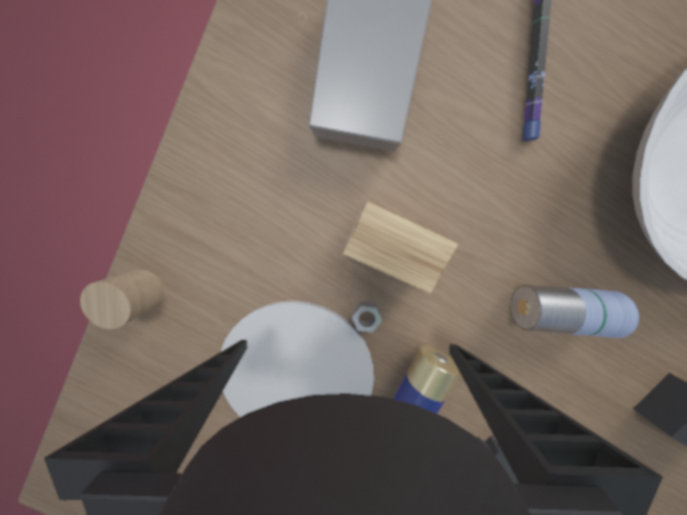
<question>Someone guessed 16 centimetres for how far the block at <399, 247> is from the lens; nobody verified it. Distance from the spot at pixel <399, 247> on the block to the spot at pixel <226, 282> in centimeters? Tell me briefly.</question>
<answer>Looks like 11.1 centimeters.</answer>
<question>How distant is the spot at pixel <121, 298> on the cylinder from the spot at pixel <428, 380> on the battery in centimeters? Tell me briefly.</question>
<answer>roughly 17.7 centimeters</answer>
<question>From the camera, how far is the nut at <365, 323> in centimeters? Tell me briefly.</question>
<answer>About 16.2 centimeters.</answer>
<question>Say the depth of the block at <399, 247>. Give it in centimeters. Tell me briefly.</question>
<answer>Somewhere near 12.8 centimeters.</answer>
